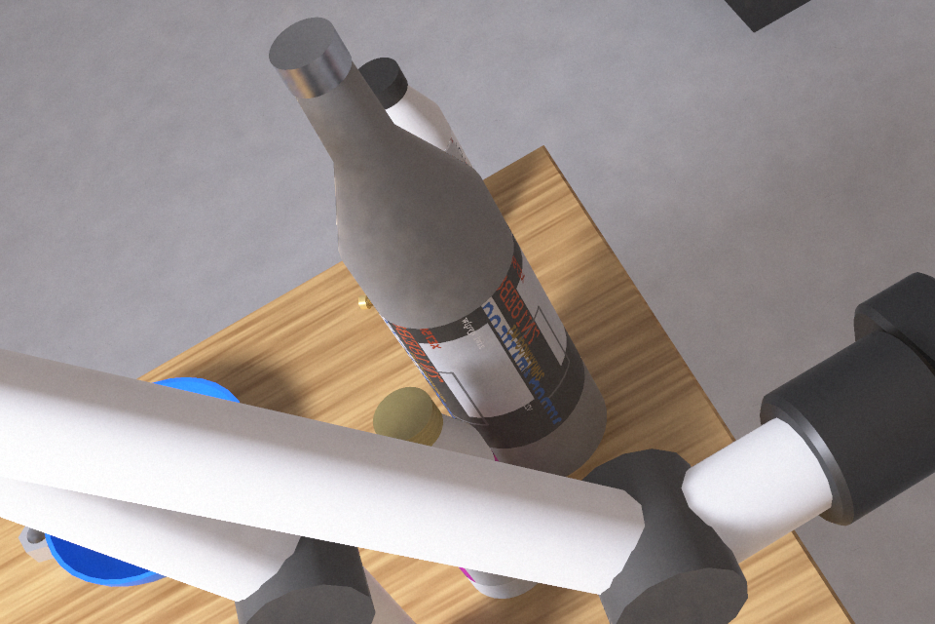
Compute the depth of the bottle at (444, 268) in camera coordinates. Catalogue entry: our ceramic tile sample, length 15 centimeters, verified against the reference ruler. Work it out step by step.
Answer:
Real span ≈ 7.3 cm
Endpoints: (366, 294), (495, 204)
Apparent span = √((495 − 366)² + (294 − 204)²) = 157 px
Focal length ≈ 1480 px
Depth = focal length × real span ÷ apparent span = 1480 × 7.3 ÷ 157 = 68.8 cm
